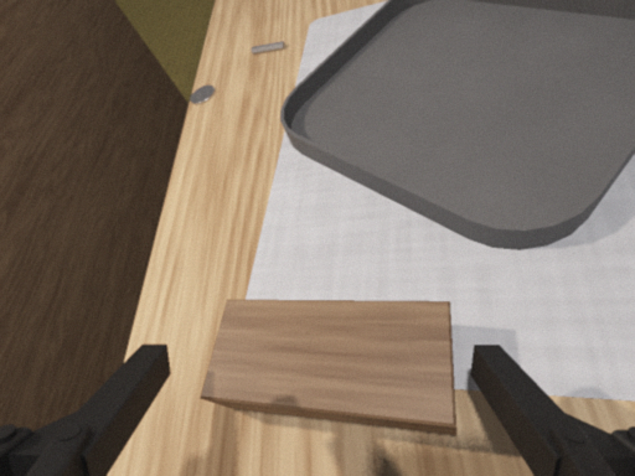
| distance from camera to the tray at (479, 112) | 22.4 centimetres |
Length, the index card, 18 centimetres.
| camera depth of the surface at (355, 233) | 20.9 centimetres |
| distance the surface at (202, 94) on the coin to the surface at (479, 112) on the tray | 23.8 centimetres |
